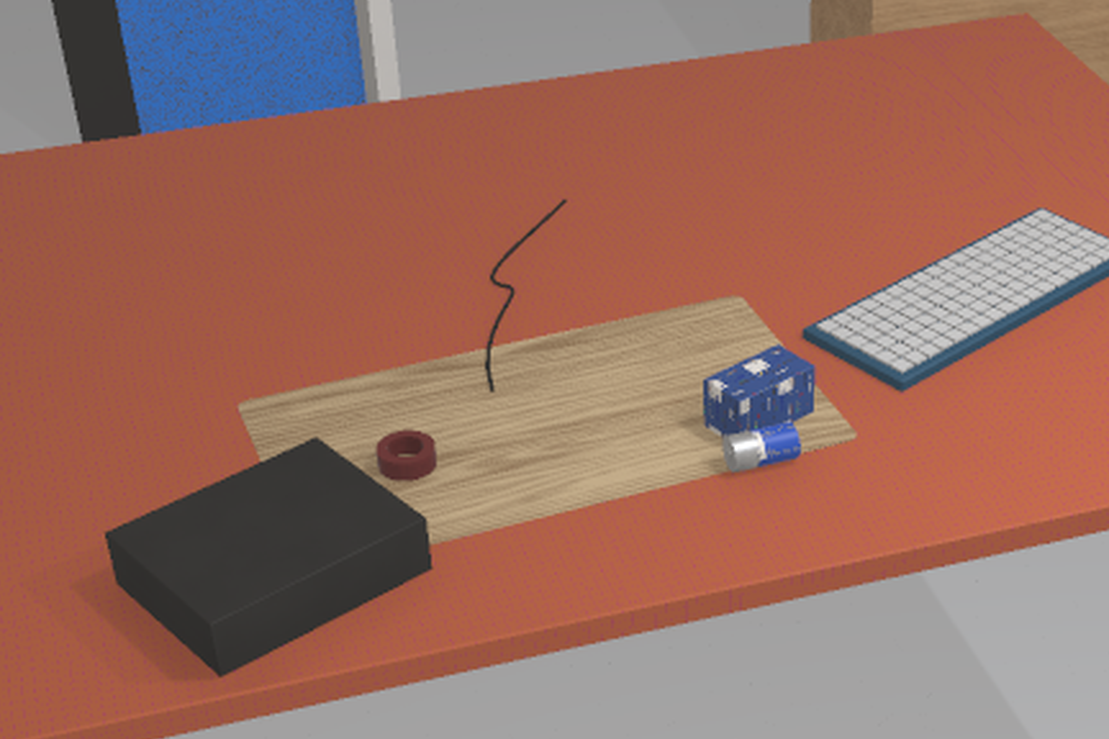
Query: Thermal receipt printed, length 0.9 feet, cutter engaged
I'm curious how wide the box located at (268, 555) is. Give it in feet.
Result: roughly 0.7 feet
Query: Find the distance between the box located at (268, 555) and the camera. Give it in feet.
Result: roughly 5.2 feet
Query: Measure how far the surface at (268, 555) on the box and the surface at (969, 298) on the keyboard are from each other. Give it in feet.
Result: roughly 2.5 feet
